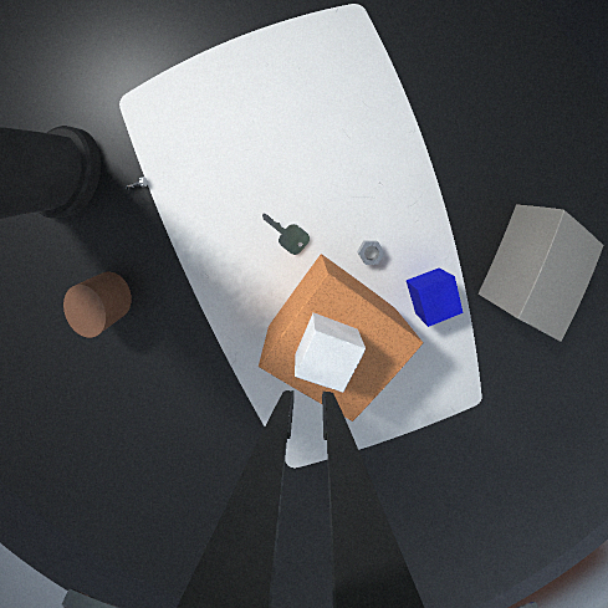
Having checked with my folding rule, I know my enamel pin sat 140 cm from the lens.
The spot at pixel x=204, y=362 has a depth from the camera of 31.2 cm.
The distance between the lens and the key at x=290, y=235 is 27.3 cm.
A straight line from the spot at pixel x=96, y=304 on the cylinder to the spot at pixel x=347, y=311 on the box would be 20.5 cm long.
